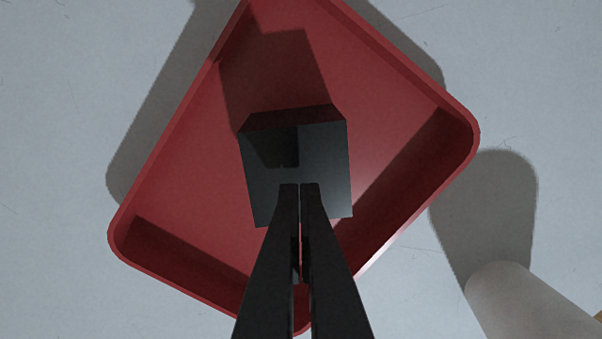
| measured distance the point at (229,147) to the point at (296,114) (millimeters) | 54 |
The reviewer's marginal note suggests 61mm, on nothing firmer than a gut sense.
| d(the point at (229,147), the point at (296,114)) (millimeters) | 54 |
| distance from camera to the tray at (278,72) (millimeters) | 177 |
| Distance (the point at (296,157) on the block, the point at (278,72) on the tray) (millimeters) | 63 |
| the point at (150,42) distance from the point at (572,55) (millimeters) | 250 |
